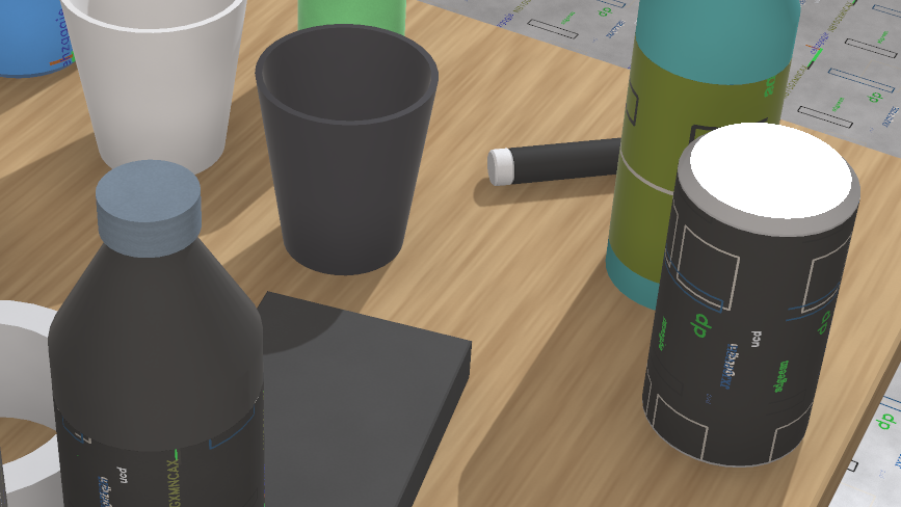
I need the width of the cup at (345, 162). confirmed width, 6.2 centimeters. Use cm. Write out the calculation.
Real size = 6.2 cm (your figure)
Answer: 6.2 cm
